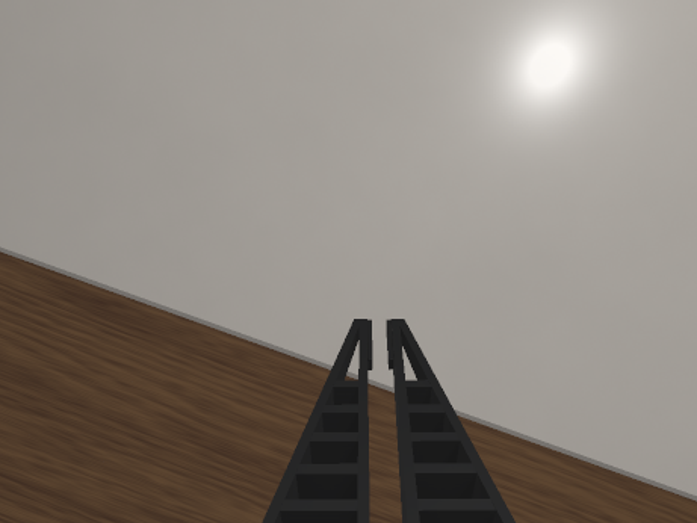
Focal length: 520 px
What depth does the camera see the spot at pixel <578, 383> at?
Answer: 196 mm
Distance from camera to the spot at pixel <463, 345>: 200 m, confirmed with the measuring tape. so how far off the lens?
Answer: It looks closer to 200 mm, so I'd double-check that 200 m.
